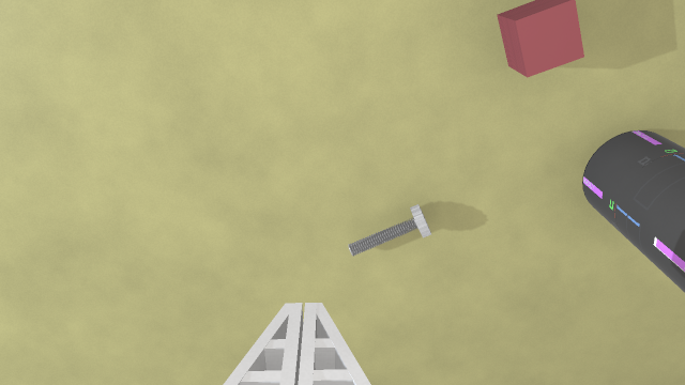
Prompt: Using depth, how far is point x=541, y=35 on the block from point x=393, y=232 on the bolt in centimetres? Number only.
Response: 12.9

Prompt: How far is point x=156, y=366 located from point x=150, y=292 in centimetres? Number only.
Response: 6.1

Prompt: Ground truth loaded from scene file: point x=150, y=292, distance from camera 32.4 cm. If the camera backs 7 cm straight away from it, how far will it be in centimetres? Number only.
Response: 39.4

